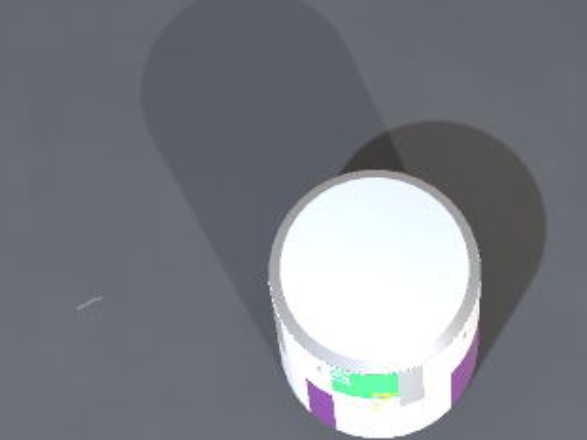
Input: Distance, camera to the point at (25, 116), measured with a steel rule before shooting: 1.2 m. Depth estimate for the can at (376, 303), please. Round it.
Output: The camera is 1.1 m from the can at (376, 303).
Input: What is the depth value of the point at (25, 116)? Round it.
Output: No need to estimate: it's 1.2 m.
